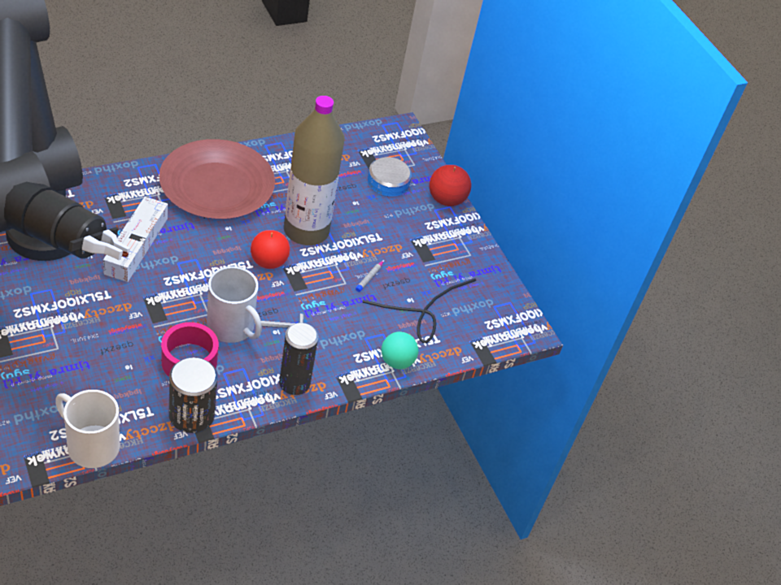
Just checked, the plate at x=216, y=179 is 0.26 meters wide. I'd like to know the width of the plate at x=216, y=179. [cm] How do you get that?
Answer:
Physical size ≈ 26.0 cm, as given
There's nothing to calculate: the width is 26.0 cm.
